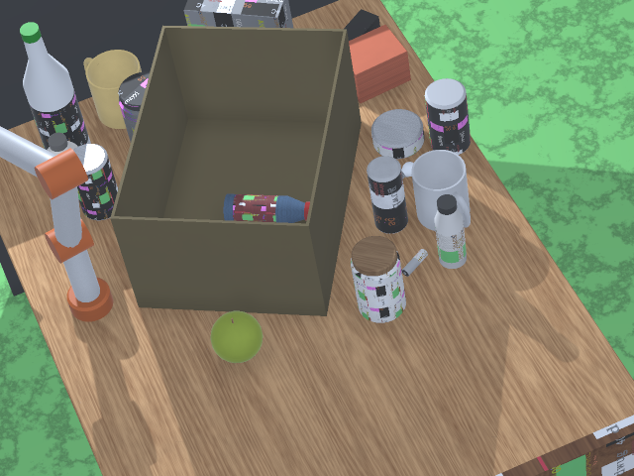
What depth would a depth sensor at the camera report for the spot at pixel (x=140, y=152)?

3.09 m

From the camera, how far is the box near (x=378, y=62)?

3.31 m

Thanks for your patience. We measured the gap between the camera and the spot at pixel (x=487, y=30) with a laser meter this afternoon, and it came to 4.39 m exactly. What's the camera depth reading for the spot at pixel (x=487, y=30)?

4.39 m

